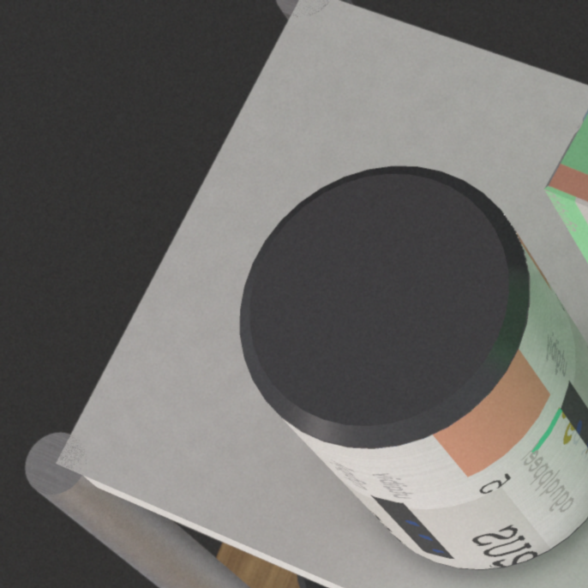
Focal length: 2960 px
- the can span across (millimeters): 72
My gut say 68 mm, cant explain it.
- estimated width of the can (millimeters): 72
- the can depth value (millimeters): 709
